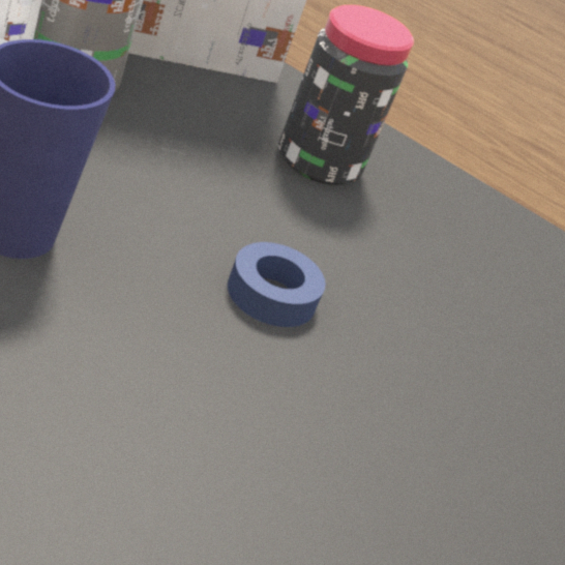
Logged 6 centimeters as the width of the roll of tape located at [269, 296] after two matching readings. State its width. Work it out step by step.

True size = 6.0 cm (as stated)
There's nothing to calculate: the width is 6.0 cm.
